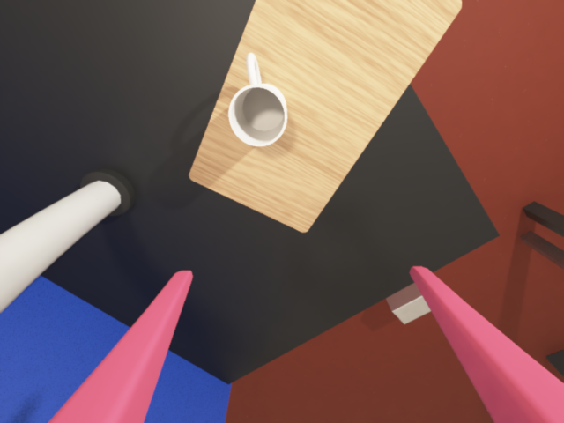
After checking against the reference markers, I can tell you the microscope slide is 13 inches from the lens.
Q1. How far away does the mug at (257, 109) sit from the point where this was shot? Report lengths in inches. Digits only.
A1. 16.1

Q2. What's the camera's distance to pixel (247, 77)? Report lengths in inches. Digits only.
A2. 15.4

